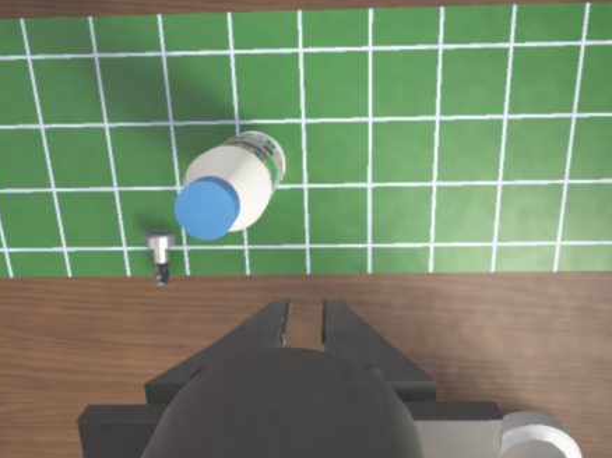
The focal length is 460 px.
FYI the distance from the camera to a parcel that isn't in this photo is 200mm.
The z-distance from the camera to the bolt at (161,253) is 371mm.
